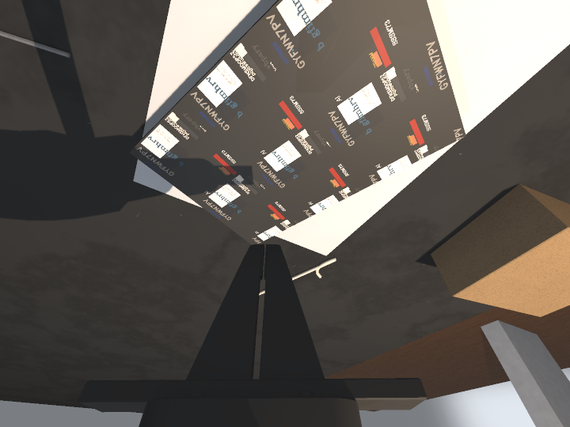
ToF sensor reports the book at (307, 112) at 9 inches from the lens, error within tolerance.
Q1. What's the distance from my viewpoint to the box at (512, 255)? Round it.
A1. around 12 inches

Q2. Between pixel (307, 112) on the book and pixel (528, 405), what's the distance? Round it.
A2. around 138 inches

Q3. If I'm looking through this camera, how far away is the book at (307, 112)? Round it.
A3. 9 inches

